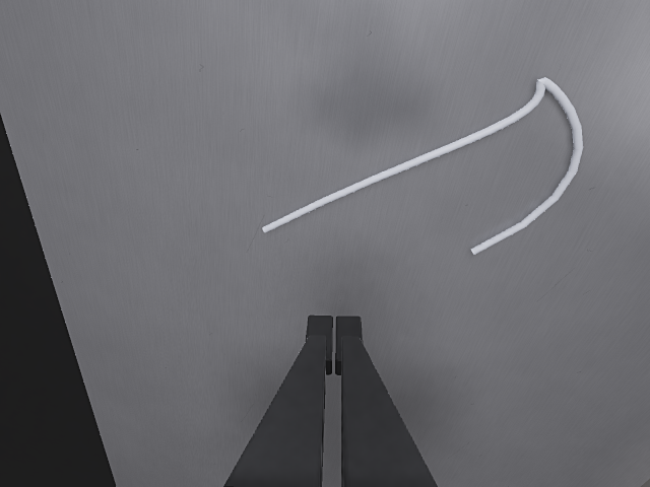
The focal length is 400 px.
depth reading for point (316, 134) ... 0.22 m
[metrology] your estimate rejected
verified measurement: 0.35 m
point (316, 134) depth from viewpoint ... 0.35 m
